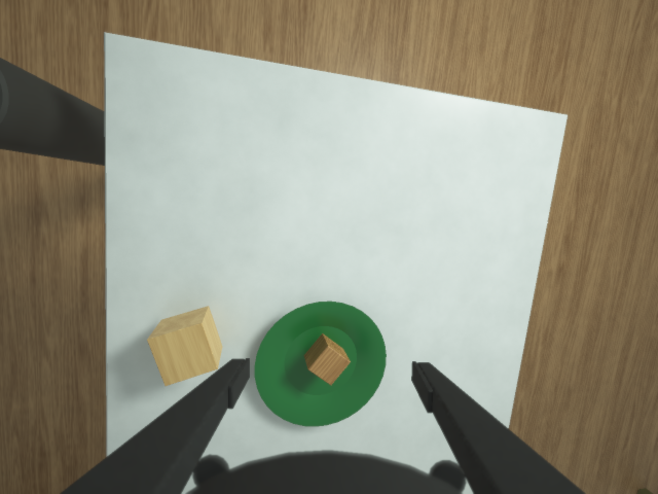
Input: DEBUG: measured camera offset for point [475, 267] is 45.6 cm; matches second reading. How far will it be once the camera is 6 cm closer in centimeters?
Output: 39.6 cm
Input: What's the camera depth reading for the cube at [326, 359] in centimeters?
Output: 38.8 cm
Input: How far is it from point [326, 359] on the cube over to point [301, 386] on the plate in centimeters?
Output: 6.8 cm
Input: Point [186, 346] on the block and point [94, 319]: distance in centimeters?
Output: 108.6 cm
